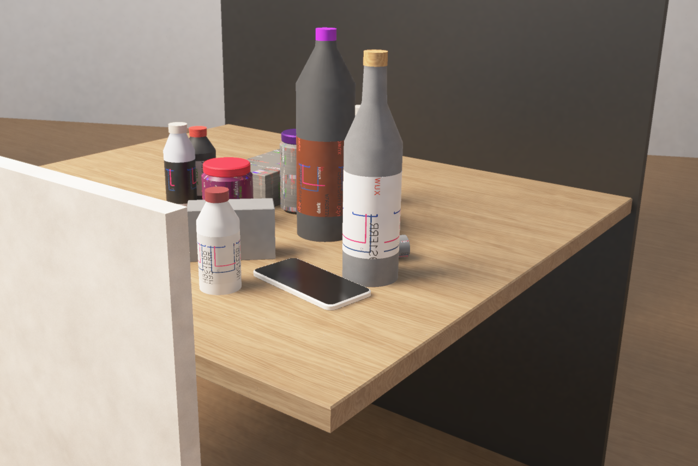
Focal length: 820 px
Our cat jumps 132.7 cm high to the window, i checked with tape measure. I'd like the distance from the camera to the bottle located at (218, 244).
102 cm
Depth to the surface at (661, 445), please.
184.8 cm
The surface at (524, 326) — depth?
168.4 cm
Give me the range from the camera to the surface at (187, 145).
133.7 cm
